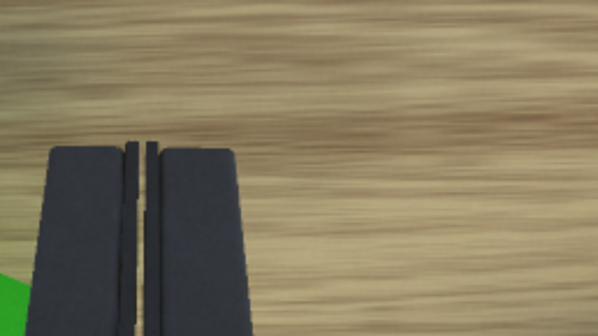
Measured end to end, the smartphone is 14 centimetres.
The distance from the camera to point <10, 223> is 16.7 centimetres.
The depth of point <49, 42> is 13.6 centimetres.
